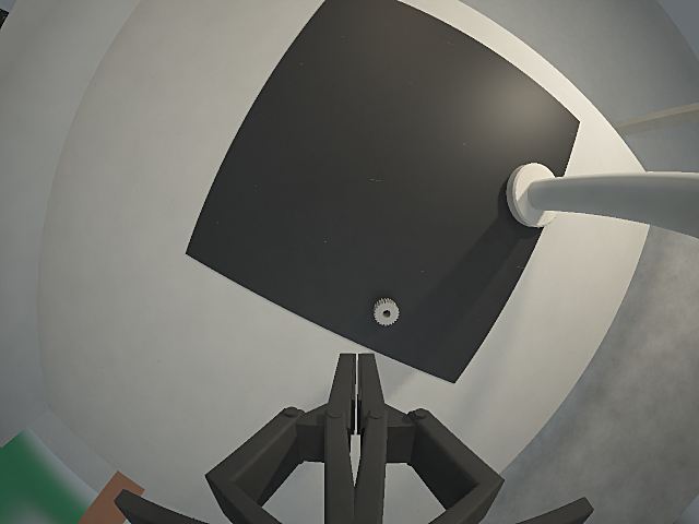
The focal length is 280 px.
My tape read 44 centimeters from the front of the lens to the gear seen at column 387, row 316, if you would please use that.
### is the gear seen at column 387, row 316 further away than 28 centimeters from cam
Yes.

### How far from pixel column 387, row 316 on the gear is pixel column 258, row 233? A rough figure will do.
It comes to 24 centimeters.

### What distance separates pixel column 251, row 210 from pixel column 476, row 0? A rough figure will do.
Straight line: 222 centimeters.

